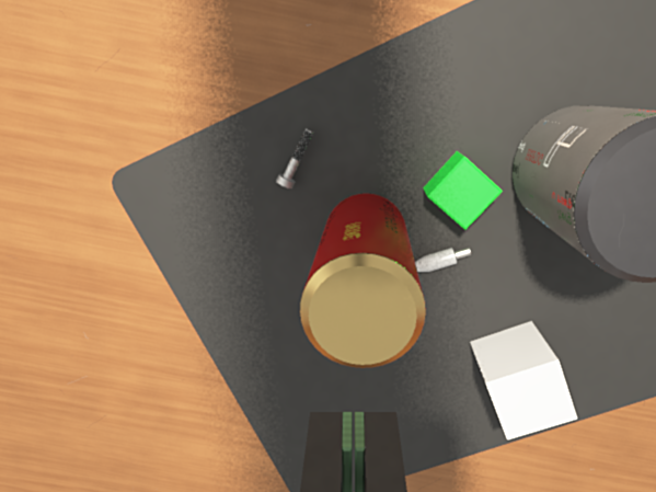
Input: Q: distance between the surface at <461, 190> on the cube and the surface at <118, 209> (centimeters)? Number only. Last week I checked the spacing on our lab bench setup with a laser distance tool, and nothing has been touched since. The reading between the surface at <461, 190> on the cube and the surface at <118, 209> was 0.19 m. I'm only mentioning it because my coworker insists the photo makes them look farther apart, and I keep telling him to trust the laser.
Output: 19
